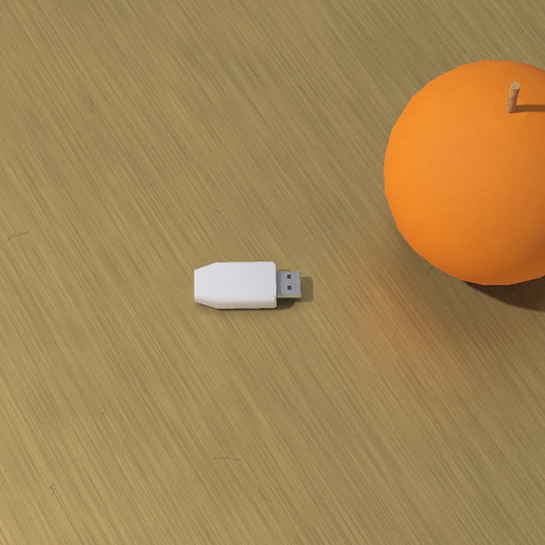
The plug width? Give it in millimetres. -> 13mm
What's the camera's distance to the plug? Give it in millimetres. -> 460mm
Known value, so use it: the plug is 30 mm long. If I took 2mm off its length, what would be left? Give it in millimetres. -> 28mm
